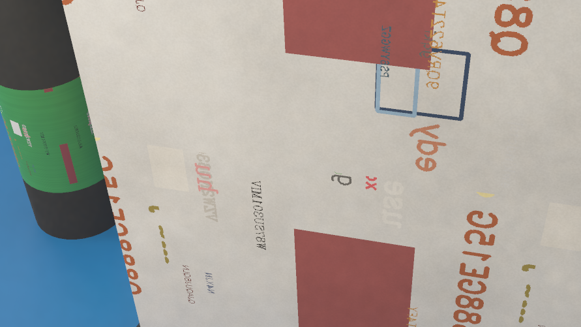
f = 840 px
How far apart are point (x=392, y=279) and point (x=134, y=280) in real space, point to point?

0.119 metres.

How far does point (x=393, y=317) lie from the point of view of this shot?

0.353 metres.

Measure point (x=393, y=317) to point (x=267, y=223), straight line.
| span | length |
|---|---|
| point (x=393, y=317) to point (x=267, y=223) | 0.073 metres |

0.073 metres.

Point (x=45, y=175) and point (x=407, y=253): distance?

0.273 metres.

